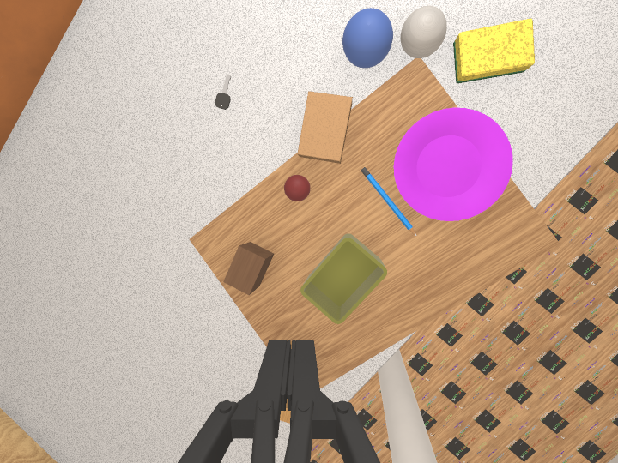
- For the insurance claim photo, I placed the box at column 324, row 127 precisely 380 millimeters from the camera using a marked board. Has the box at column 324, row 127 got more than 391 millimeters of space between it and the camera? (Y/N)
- N
